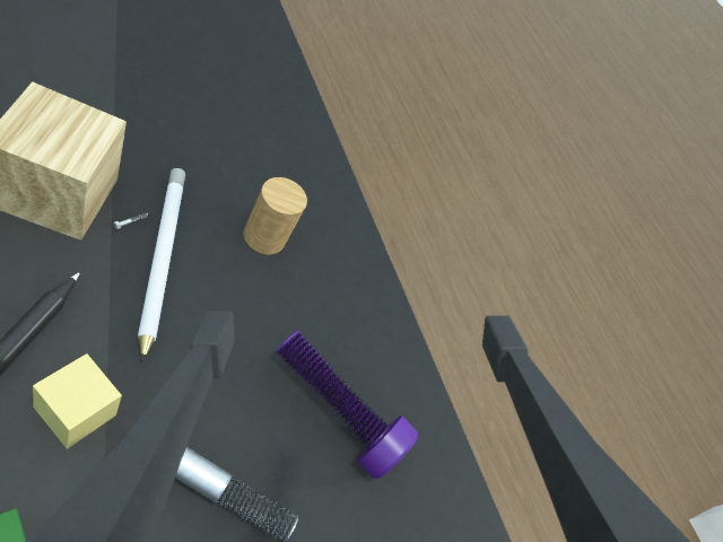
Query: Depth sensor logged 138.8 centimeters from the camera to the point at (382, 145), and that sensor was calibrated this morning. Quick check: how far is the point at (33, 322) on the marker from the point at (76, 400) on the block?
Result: 4.3 centimeters
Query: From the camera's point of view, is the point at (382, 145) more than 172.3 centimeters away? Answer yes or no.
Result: no
